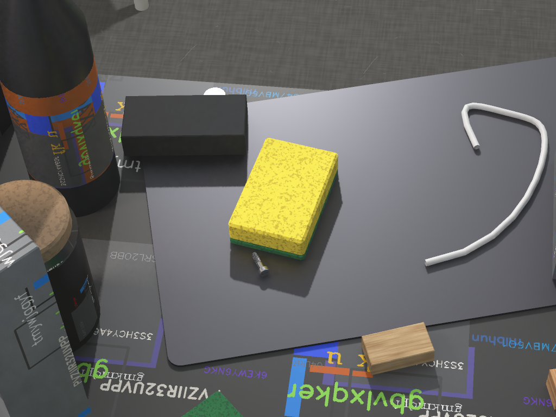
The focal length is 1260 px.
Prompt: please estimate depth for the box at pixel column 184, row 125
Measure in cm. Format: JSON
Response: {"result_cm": 110.2}

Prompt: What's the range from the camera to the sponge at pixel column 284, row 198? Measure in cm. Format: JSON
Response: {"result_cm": 104.8}

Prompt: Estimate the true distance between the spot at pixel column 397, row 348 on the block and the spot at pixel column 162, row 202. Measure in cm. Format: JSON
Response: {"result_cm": 25.1}

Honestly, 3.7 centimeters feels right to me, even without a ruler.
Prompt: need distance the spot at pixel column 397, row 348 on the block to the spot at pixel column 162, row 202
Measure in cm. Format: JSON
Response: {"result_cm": 25.1}

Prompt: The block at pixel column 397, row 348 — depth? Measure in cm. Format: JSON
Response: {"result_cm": 96.9}

